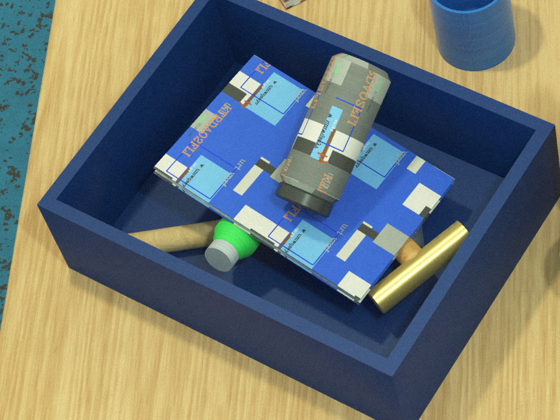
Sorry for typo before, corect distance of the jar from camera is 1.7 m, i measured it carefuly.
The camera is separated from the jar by 1.7 m.
